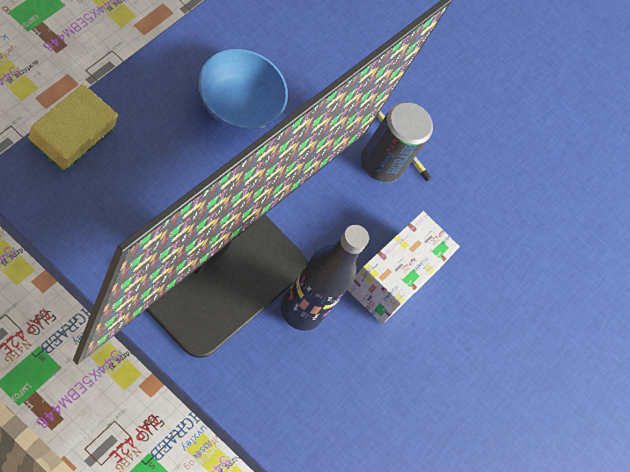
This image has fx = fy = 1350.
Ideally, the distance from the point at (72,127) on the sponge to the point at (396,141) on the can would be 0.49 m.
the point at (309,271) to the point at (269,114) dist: 0.31 m
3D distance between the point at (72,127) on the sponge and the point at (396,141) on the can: 0.43 m
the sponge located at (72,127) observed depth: 1.77 m
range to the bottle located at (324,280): 1.66 m
